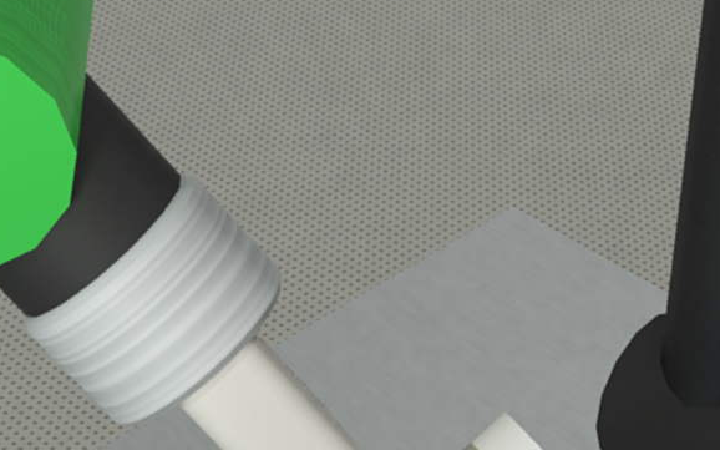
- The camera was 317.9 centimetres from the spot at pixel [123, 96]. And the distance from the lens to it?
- 317.9 centimetres
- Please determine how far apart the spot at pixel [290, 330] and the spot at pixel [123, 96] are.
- 58.8 centimetres
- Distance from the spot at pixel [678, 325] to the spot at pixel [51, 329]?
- 34.6 centimetres
